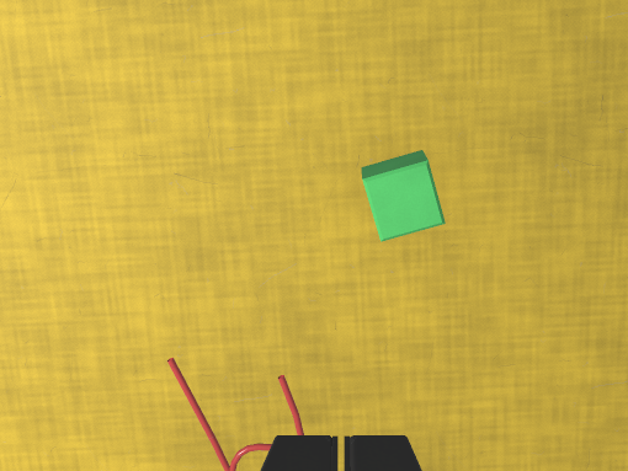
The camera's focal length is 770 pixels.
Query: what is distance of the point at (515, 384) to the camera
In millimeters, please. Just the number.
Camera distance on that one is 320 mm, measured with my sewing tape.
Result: 320
